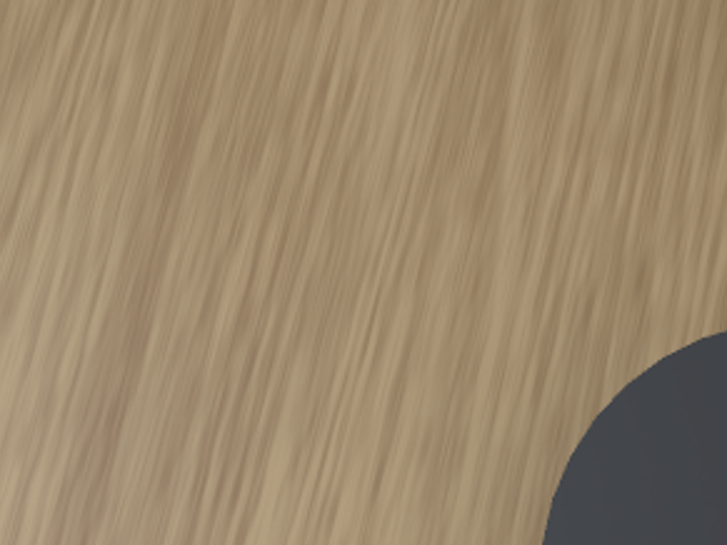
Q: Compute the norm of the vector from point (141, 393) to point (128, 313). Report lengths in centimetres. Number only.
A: 1.5
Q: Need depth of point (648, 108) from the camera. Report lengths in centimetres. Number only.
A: 21
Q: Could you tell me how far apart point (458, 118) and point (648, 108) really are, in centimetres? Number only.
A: 3.5
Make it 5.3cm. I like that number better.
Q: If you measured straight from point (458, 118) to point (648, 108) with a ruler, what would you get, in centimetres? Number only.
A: 3.5
